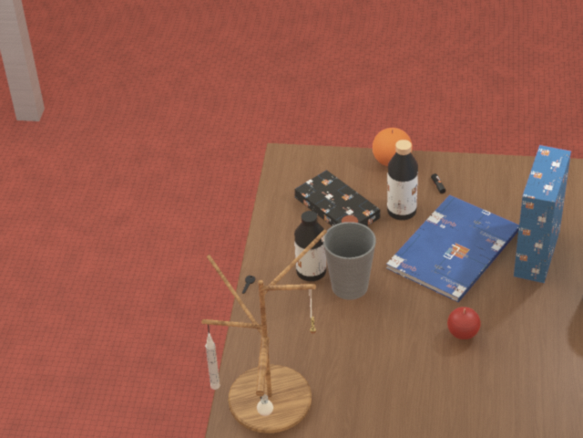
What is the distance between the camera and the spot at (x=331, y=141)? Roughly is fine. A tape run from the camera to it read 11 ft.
11 ft.
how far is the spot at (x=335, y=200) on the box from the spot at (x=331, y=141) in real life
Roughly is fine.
Approximately 4 ft.
